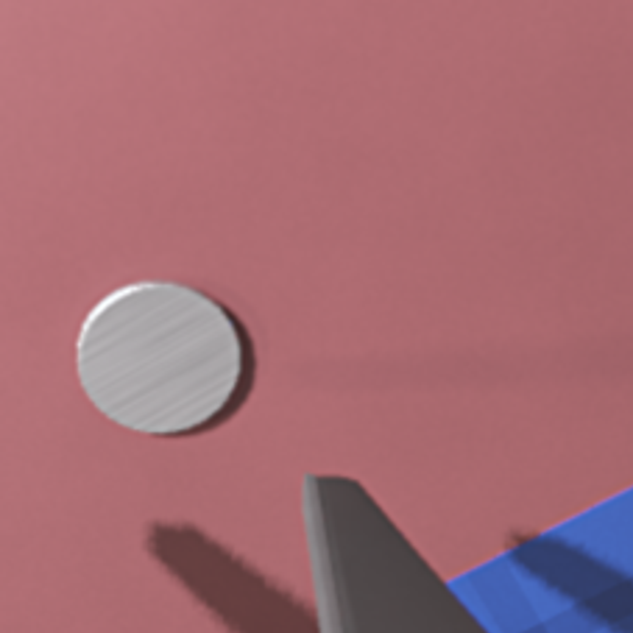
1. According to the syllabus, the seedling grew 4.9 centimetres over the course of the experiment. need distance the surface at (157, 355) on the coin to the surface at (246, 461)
about 2 centimetres
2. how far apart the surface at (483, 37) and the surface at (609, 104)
about 1.7 centimetres
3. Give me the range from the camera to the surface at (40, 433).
about 16.5 centimetres
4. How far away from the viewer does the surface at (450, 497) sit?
about 17.5 centimetres
